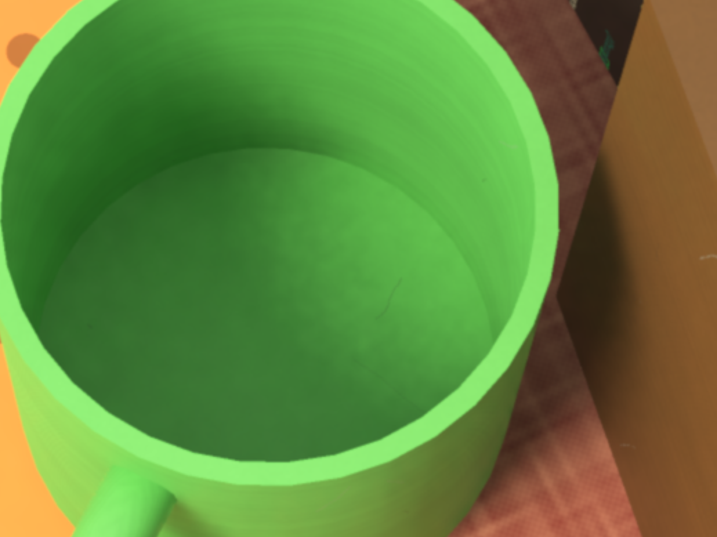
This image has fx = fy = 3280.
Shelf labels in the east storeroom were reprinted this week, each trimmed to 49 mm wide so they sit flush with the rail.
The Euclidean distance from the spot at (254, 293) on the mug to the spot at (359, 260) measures 17 mm.
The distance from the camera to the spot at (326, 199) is 505 mm.
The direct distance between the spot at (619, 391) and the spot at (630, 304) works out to 28 mm.
